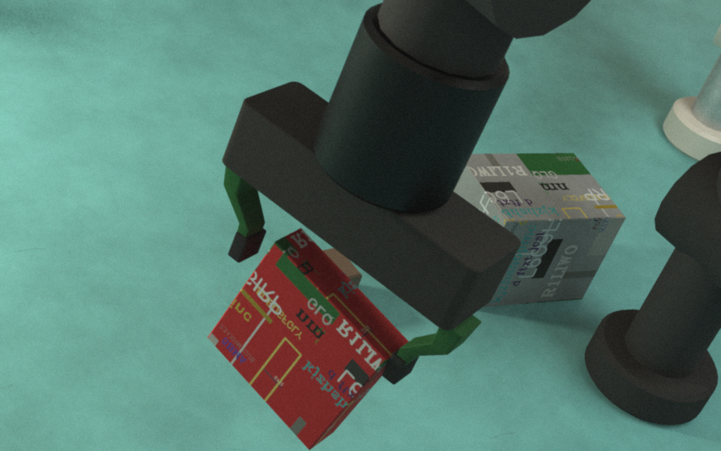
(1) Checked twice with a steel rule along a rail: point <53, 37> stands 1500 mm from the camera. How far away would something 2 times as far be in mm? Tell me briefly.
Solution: Going by the figure you gave, it's 3000 mm.
